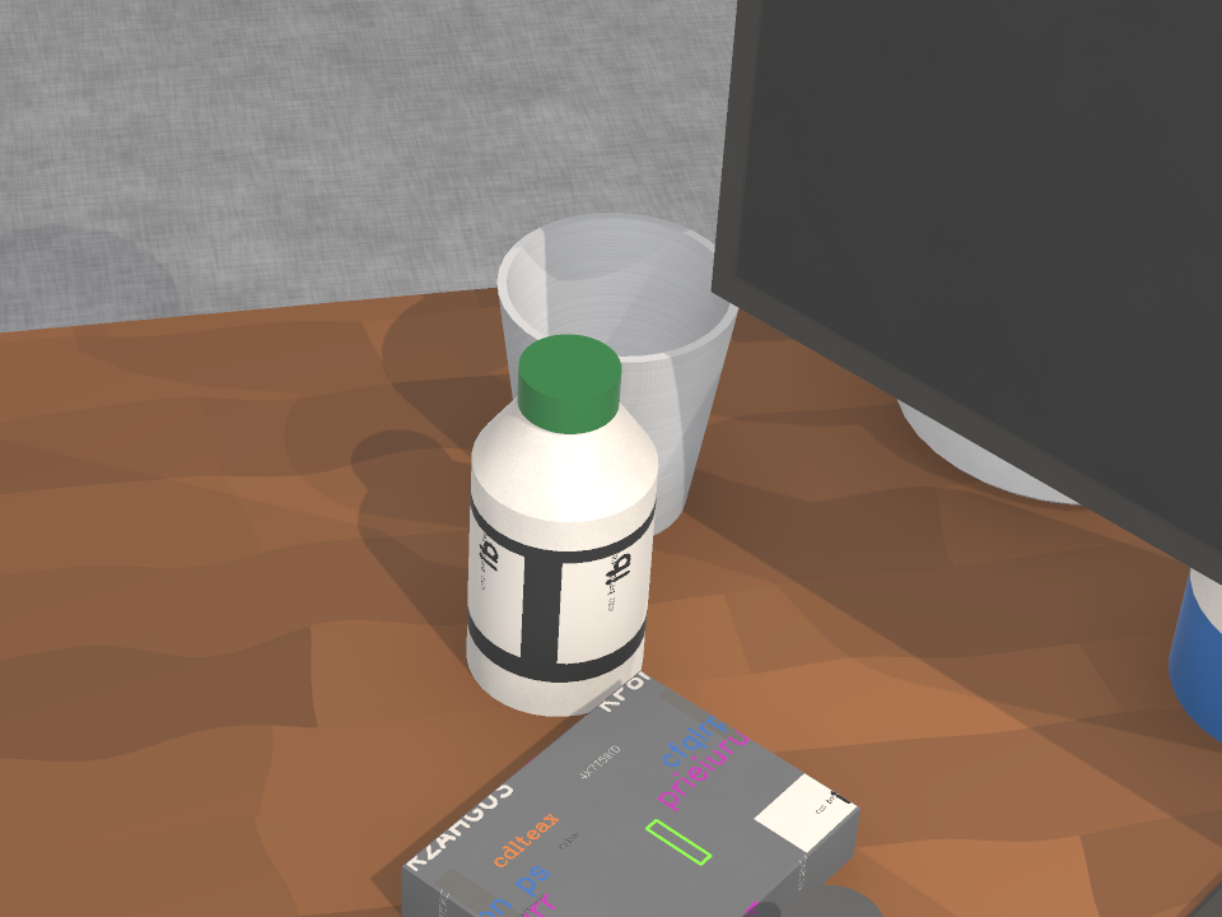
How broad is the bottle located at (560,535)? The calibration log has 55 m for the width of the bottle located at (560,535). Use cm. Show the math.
55 m can't be right, so I'll go by the picture.
Distance from the camera ≈ 90.3 cm
Opposite edges: (470, 522), (653, 528)
Span in the image = √((653 - 470)² + (528 - 522)²) = 183 px
Focal length ≈ 3030 px
Physical span = distance from the camera · span in the image / focal length = 90.3 · 183 / 3030 = 5.5 cm
